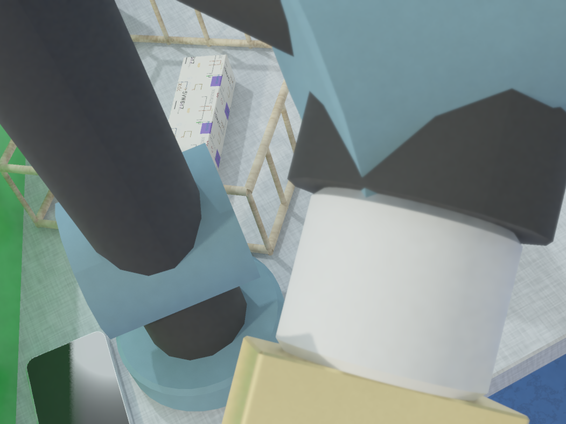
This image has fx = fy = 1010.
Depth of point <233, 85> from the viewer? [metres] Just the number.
1.02
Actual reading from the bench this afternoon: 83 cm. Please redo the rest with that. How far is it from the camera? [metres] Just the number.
0.83
